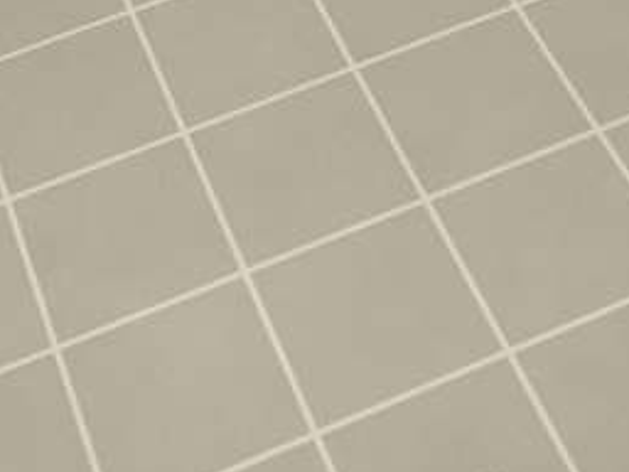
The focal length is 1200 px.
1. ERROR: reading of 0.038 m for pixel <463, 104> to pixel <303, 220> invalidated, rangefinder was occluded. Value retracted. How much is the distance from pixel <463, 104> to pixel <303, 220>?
0.027 m
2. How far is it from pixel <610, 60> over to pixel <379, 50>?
0.032 m
